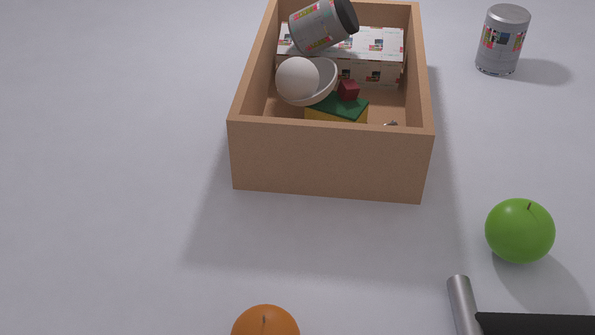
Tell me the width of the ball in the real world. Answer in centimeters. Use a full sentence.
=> The width across the ball works out to 6.4 cm.
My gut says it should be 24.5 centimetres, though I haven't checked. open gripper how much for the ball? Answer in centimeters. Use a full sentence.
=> Measured across, the ball comes to 6.4 cm.
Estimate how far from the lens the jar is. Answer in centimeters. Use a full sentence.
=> The camera depth at the jar is 82.7 cm.
